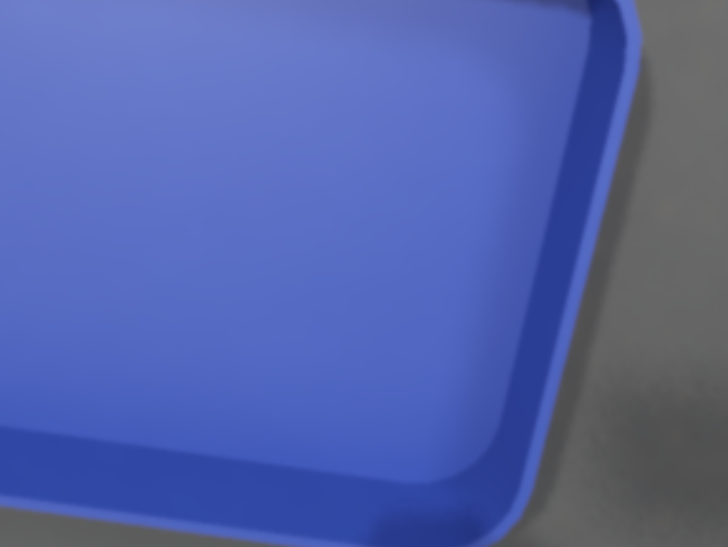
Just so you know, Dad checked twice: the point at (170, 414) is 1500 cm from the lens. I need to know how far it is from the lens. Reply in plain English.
It looks closer to 22.4 cm, so I'd double-check that 1500 cm.
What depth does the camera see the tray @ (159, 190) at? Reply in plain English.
Around 20.5 cm.
